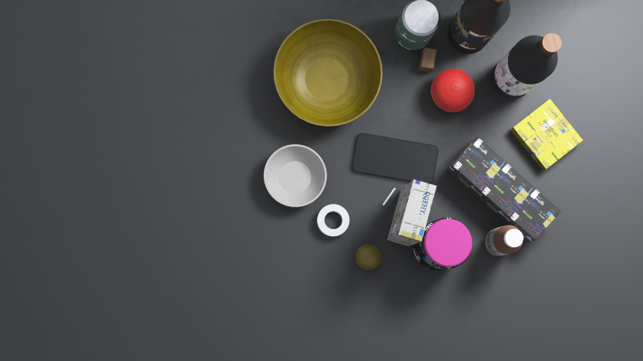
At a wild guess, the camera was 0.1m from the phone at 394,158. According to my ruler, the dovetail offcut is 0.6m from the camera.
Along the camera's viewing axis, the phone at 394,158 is 2.1m out.
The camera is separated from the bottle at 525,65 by 1.9m.
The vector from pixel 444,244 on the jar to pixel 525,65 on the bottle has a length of 0.3m.
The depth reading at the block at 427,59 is 2.1m.
